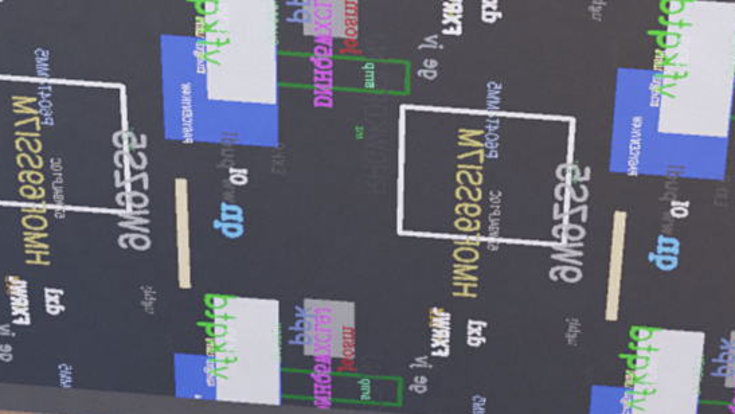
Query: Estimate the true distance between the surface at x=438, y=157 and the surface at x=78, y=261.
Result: 9.9 cm.
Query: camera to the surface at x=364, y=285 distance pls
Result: 81.1 cm.
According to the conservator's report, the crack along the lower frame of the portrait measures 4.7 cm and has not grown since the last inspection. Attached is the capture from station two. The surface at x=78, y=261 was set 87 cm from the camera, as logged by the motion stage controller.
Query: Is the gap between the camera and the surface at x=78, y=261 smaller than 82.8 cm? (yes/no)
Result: No.
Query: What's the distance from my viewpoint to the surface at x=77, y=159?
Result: 84.4 cm.
